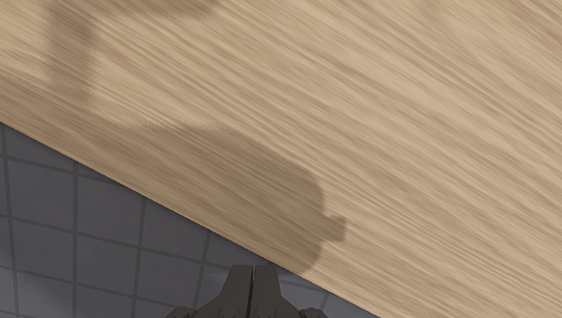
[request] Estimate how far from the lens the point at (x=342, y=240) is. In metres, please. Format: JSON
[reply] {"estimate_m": 0.127}
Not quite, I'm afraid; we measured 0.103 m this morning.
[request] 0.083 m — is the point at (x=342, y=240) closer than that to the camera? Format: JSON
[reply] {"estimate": false}
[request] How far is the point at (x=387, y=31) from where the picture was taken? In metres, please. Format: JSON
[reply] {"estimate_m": 0.08}
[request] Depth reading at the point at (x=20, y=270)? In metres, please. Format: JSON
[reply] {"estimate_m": 0.115}
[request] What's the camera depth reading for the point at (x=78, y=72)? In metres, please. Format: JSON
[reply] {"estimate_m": 0.087}
